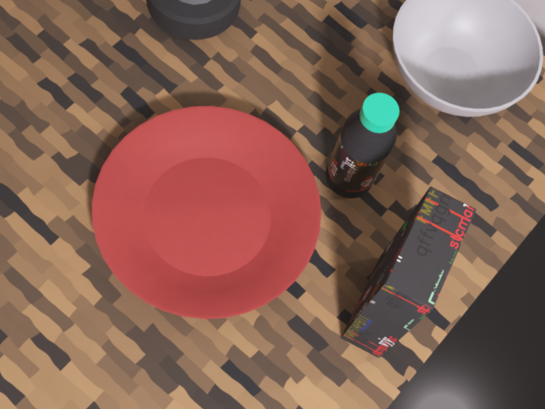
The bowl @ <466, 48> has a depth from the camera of 85.7 cm.
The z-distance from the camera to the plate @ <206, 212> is 76 cm.
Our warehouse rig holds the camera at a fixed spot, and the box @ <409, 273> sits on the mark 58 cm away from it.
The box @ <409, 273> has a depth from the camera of 58 cm.
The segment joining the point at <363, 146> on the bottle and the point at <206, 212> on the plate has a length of 16.1 cm.
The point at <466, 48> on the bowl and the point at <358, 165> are 22.6 cm apart.
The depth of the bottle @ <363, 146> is 69 cm.
